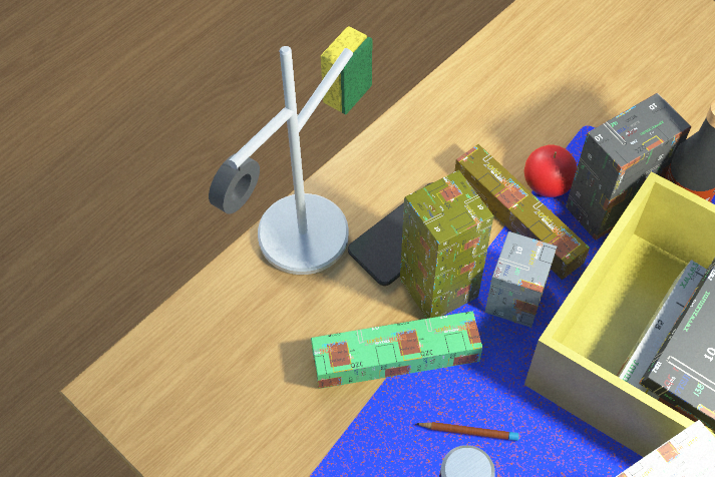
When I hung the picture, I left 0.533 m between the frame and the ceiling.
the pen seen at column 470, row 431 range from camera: 1.212 m
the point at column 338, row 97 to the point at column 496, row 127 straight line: 0.283 m
